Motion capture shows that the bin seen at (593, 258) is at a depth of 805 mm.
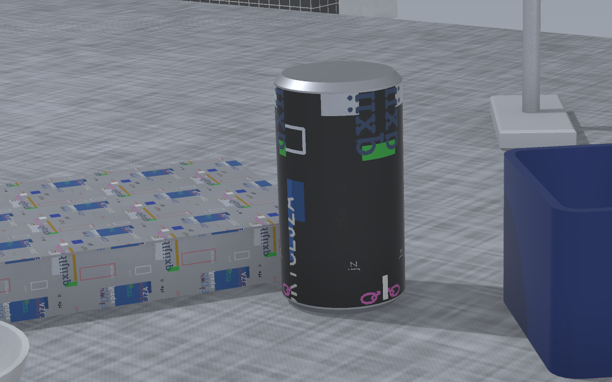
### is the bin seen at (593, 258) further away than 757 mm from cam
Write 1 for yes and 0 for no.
1

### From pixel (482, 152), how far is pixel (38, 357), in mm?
It comes to 558 mm.

